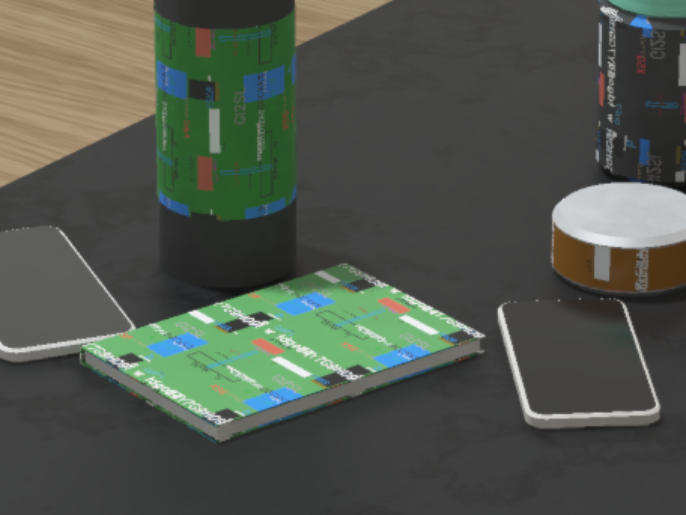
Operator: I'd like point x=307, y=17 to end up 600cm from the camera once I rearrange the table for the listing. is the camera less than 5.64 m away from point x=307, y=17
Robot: Yes.
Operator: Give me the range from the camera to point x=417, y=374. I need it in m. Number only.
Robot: 2.26
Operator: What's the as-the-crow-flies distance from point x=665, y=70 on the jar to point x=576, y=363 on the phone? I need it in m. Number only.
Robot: 0.27
